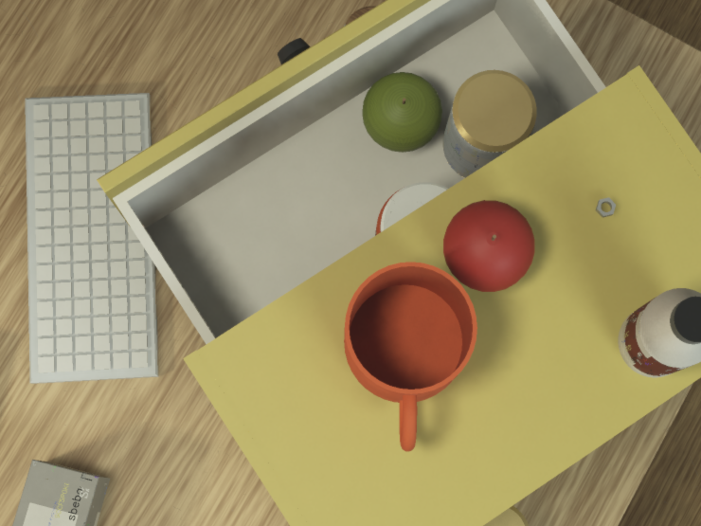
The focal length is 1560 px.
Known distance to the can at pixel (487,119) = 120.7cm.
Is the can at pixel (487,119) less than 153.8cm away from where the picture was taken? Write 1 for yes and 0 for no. 1
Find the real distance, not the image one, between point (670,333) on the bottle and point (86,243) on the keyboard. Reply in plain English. In the real scene, point (670,333) on the bottle and point (86,243) on the keyboard are separated by 78.7cm, point to point.
